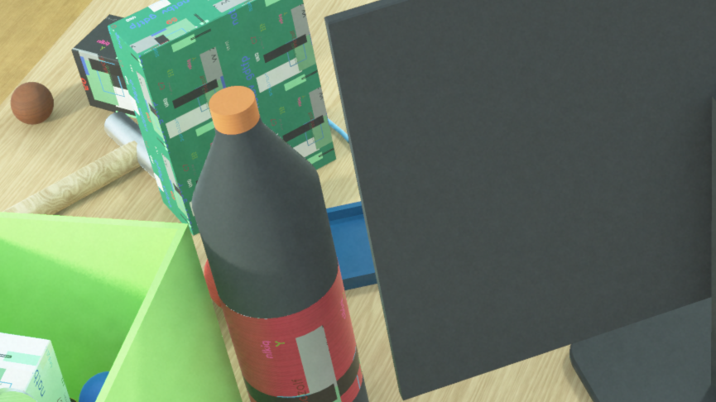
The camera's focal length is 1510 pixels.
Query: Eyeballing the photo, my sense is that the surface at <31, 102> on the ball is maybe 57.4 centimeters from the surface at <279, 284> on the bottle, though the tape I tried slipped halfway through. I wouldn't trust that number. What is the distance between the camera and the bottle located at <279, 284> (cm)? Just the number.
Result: 101.2
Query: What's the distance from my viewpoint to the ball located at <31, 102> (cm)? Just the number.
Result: 147.7
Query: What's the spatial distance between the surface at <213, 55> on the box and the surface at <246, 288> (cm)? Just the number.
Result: 30.1
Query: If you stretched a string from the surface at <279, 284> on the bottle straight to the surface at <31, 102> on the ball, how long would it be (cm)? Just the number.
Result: 55.8
